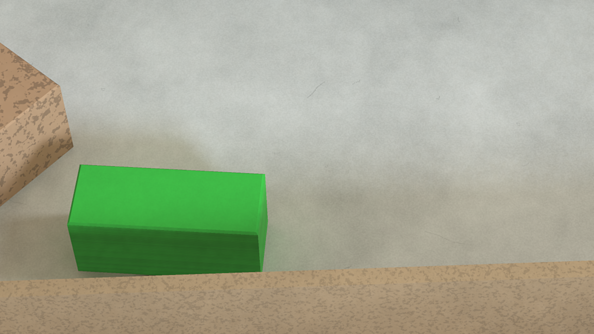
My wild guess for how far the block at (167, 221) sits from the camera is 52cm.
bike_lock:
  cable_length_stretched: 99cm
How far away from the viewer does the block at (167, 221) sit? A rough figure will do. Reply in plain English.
The block at (167, 221) sits 65cm from the camera.
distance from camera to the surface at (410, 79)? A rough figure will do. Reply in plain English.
The surface at (410, 79) has a depth from the camera of 75cm.
